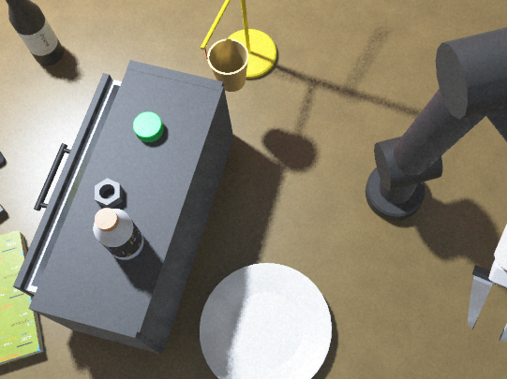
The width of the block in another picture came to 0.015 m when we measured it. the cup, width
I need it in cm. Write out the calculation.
Distance ≈ 117.3 cm
Endpoints: (209, 65), (246, 65)
Size in pixels = 246 − 209 = 37 px
Focal length ≈ 680 px
Actual size = distance × size in pixels / focal length = 117.3 × 37 / 680 = 6.4 cm
